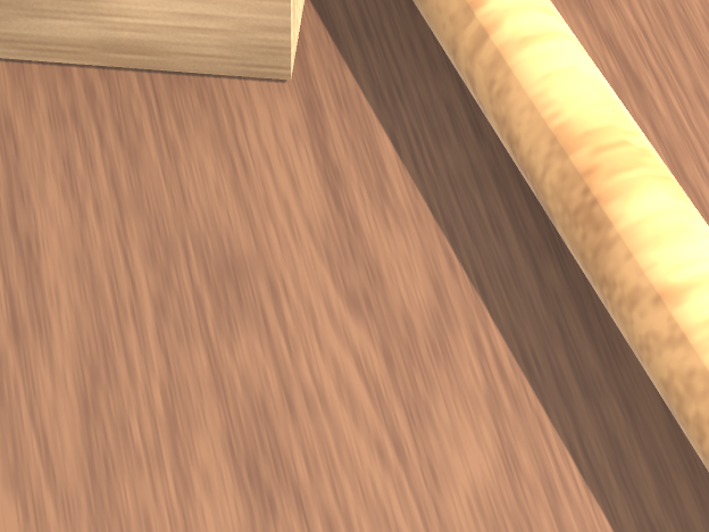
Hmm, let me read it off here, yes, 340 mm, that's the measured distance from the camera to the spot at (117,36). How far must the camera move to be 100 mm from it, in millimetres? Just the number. 240
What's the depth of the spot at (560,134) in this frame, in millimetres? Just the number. 310
